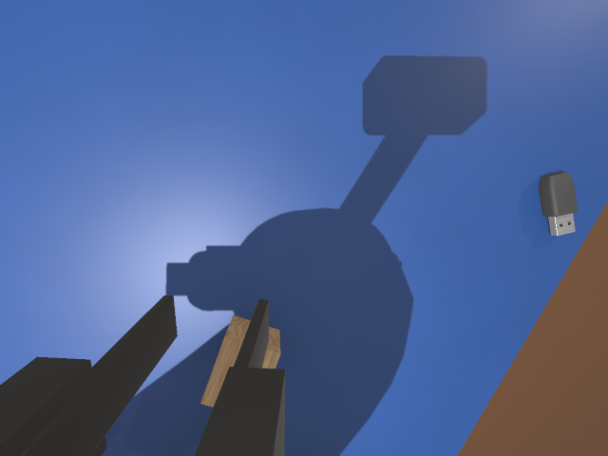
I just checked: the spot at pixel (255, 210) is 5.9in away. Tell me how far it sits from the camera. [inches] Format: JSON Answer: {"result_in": 5.9}
